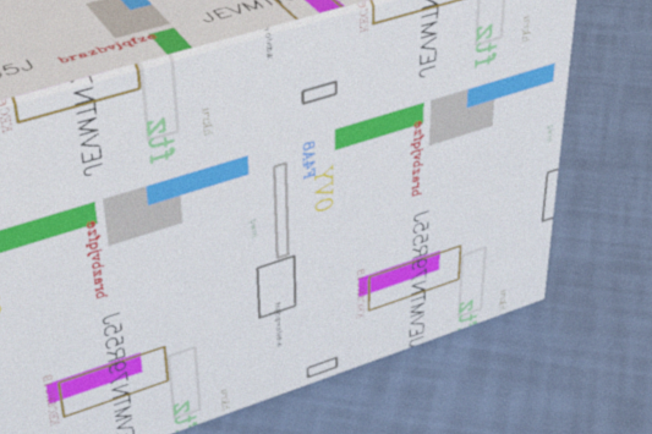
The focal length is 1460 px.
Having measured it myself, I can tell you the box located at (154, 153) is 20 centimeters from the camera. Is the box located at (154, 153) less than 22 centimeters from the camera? Yes.
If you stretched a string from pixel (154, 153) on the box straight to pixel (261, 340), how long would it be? Roughly 4 centimeters.
